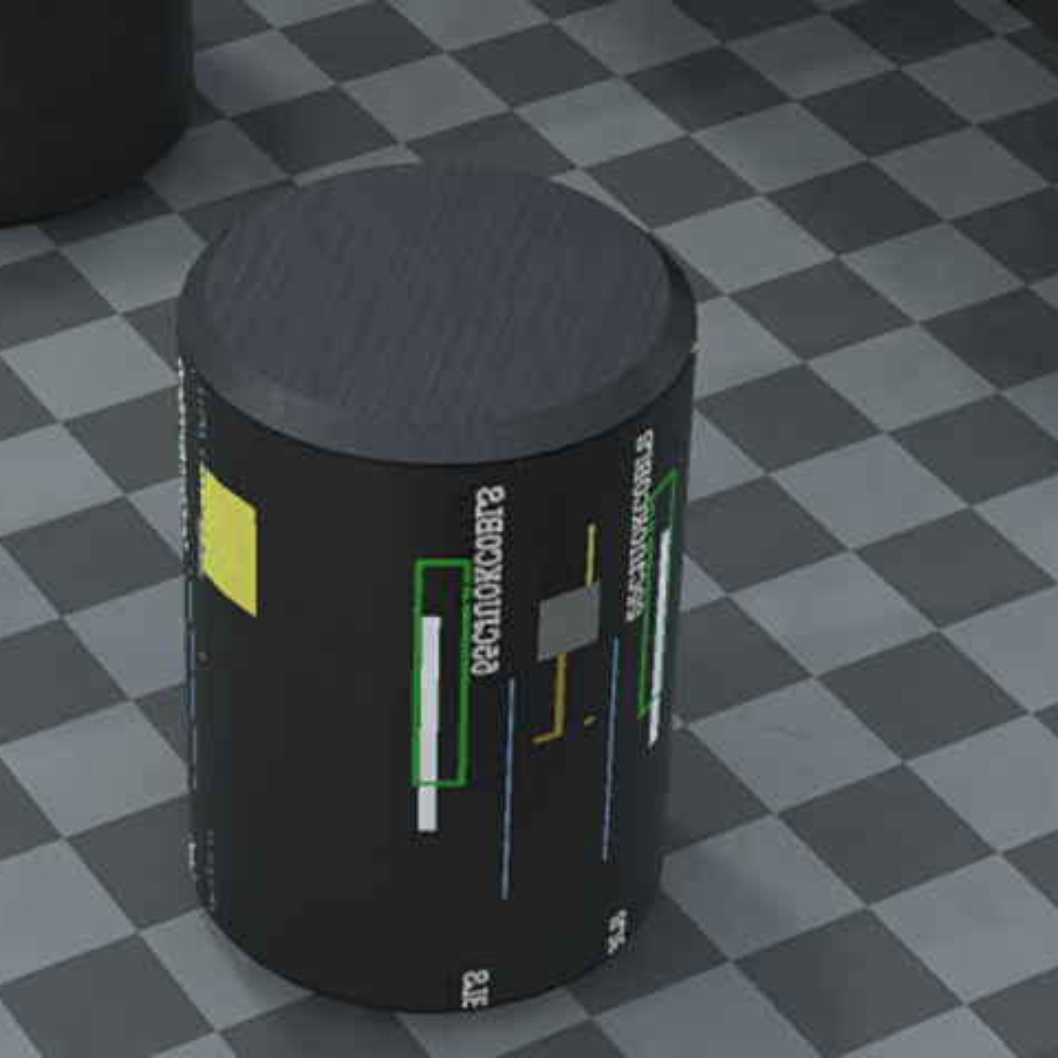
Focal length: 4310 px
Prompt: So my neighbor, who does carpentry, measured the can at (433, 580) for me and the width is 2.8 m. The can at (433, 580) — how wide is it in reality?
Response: I think there's been a mix-up: it looks like 2.8 inches, not 2.8 m.

